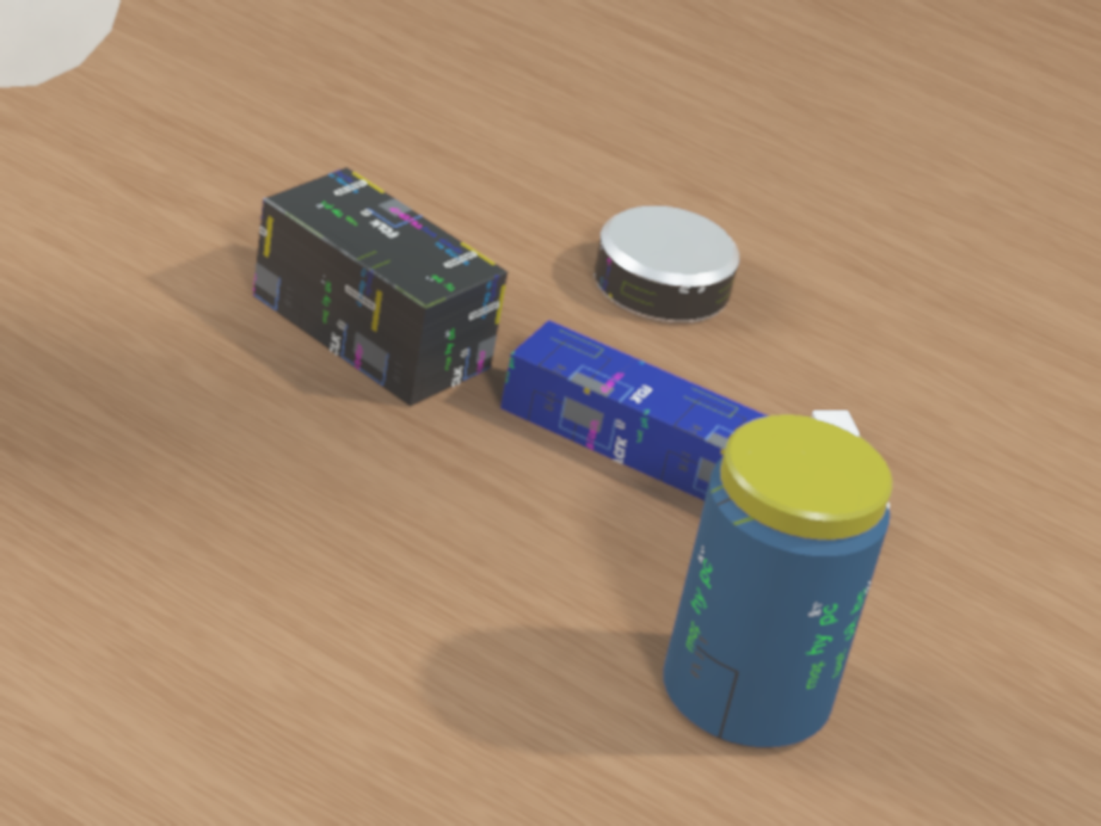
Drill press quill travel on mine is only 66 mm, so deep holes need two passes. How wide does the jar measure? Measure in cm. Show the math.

Distance: about 115.6 cm
Endpoints: (690, 559), (863, 603)
Size in pixels = sqrt((863 - 690)^2 + (603 - 559)^2) = 179 px
Focal length: about 2470 px
Physical size = distance * size in pixels / focal length = 115.6 * 179 / 2470 = 8.4 cm
